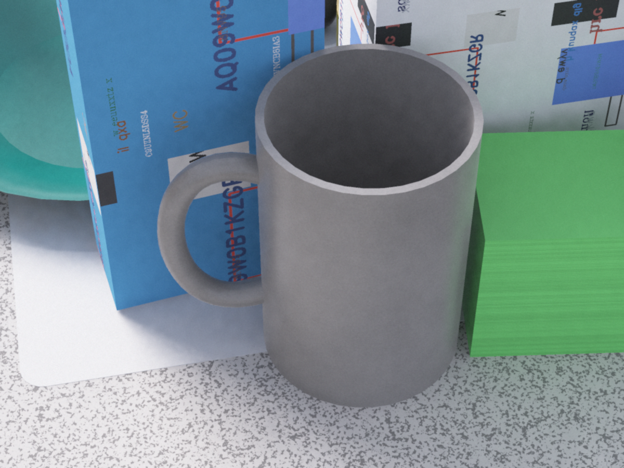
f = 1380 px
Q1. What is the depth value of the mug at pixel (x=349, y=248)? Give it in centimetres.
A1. 45.5 centimeters

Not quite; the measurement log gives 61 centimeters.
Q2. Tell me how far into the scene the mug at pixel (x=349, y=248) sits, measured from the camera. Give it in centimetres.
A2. 61 centimeters

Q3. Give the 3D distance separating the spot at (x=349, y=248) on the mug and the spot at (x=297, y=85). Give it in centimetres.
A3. 9.1 centimeters

